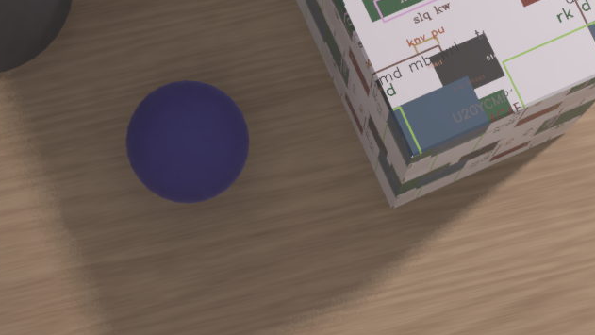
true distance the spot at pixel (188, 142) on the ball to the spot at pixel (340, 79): 5.5 cm
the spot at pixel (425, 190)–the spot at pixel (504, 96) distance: 8.9 cm
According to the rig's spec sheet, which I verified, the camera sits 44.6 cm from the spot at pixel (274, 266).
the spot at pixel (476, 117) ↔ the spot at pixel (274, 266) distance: 11.8 cm
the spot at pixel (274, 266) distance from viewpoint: 44.6 cm
